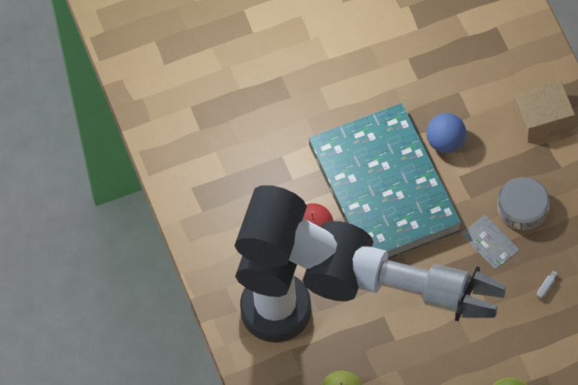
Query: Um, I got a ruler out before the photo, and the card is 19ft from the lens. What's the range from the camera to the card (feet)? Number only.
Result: 19
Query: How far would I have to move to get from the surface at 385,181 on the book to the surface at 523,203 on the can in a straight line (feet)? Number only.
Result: 1
